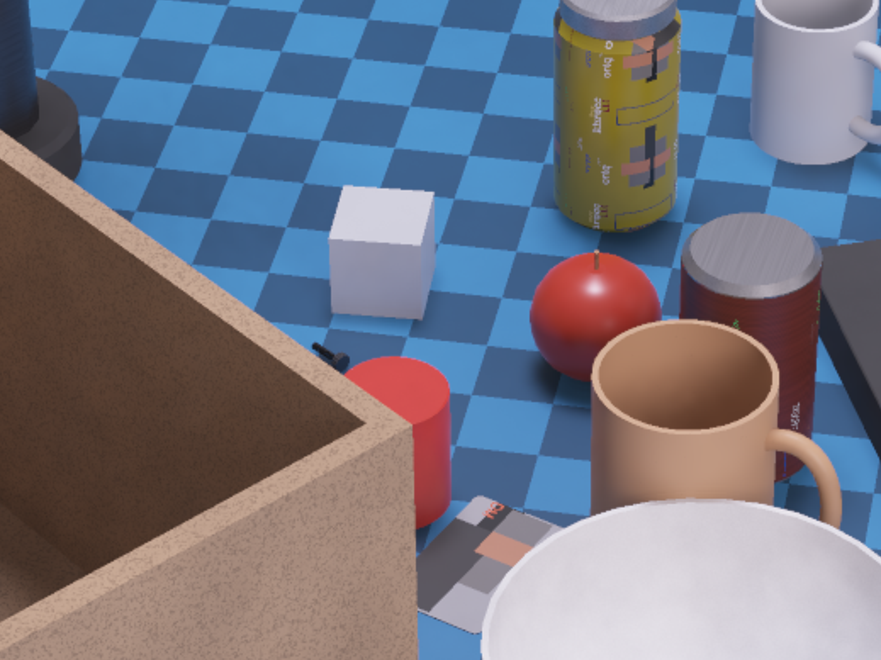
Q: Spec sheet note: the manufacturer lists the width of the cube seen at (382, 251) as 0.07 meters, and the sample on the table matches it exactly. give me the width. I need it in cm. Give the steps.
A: Actual span: about 7.0 cm (your figure)
Answer: 7.0 cm
